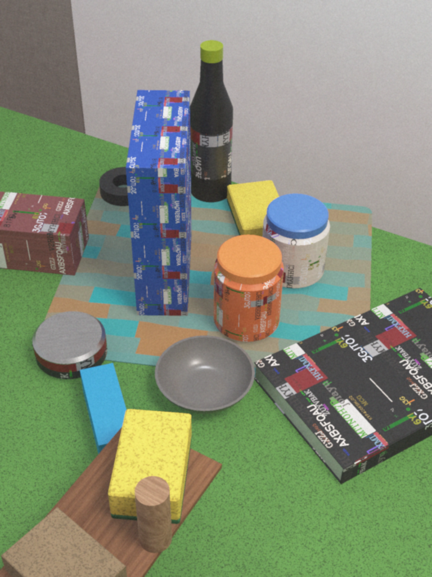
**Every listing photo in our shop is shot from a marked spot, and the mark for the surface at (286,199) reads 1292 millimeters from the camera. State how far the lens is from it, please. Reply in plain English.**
Relative to the camera, the surface at (286,199) sits at a depth of 1292 millimeters.

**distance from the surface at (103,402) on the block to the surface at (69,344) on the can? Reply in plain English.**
From the surface at (103,402) on the block to the surface at (69,344) on the can it is 116 millimeters.

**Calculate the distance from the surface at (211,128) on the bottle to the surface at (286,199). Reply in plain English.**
The distance from the surface at (211,128) on the bottle to the surface at (286,199) is 185 millimeters.

